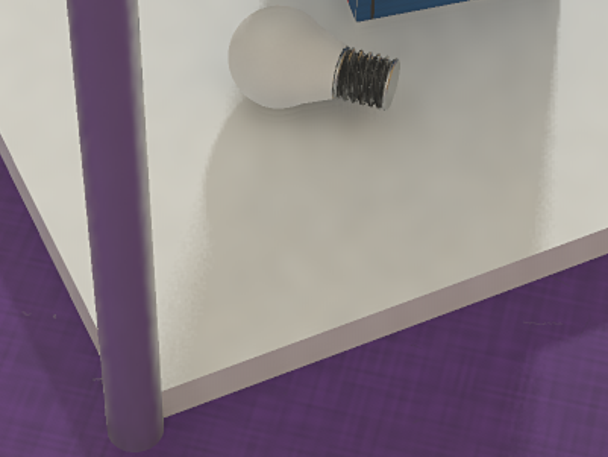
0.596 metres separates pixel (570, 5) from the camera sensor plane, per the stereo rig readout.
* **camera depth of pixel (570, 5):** 0.596 metres
